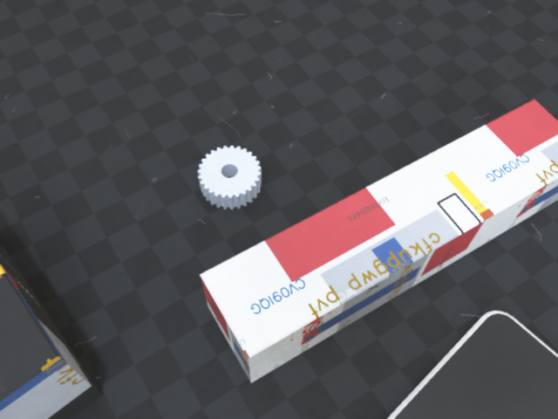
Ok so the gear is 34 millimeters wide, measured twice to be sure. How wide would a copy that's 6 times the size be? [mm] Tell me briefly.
That would be 204 millimeters.
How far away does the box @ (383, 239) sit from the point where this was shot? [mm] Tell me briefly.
That's 264 millimeters.
